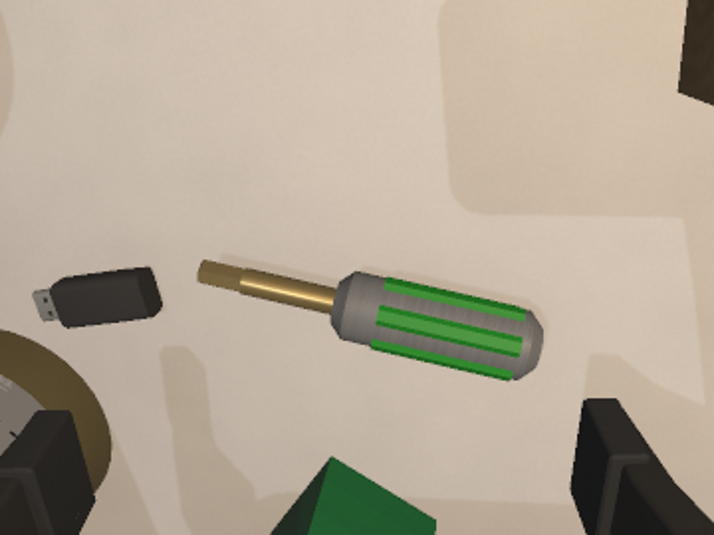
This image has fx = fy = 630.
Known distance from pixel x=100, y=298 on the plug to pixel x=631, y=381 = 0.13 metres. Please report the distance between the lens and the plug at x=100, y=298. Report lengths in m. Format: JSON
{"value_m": 0.16}
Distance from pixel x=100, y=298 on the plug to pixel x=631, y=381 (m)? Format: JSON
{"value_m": 0.13}
